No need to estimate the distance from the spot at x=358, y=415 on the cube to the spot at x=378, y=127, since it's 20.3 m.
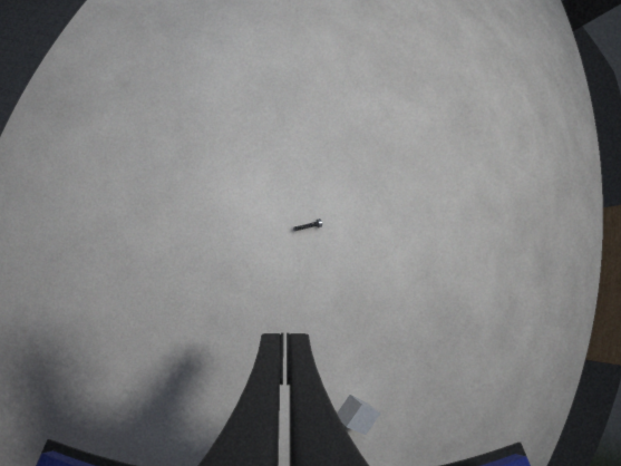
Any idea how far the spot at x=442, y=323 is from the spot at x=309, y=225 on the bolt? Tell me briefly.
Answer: My estimate is 13.6 cm.
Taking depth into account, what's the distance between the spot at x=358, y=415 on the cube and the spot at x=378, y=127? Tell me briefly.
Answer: 20.3 m can't be right. It looks like about 20.3 cm.
